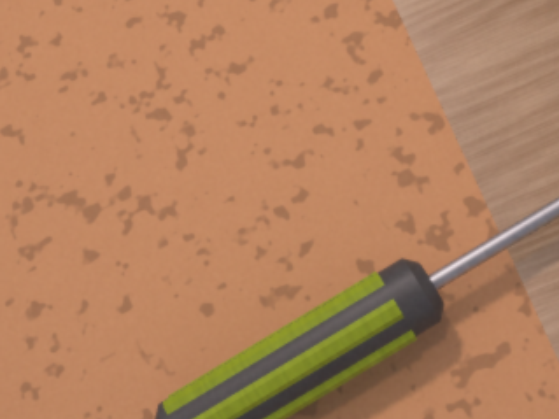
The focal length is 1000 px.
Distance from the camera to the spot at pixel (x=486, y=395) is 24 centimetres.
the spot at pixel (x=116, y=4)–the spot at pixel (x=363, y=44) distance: 8 centimetres.
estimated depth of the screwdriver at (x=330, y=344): 23 centimetres.
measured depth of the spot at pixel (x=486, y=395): 24 centimetres.
